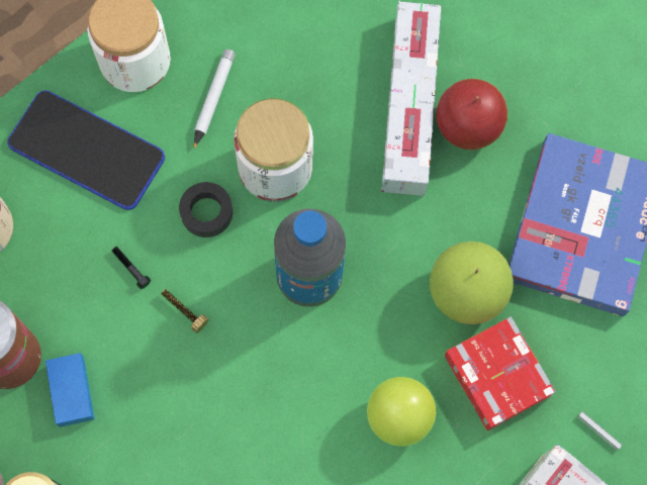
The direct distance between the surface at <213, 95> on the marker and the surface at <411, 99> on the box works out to 21cm.
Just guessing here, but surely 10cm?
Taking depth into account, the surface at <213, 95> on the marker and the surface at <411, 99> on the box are 21cm apart.
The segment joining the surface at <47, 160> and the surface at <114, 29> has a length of 16cm.
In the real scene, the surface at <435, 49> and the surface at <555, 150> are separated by 17cm, point to point.
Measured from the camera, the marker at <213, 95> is 132cm away.
